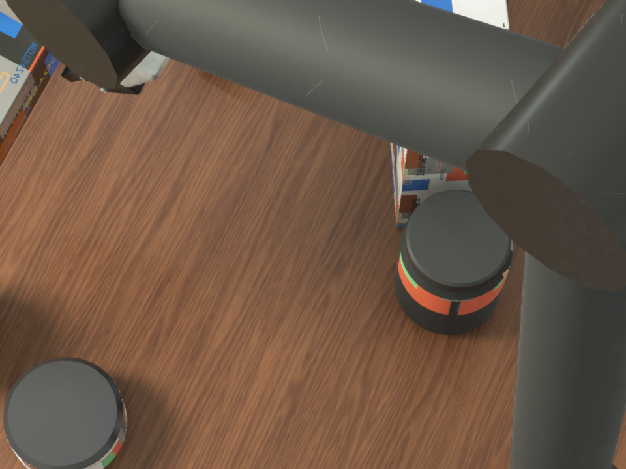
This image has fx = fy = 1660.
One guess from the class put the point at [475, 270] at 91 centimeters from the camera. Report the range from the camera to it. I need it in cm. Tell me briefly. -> The point at [475, 270] has a depth from the camera of 113.9 centimeters.
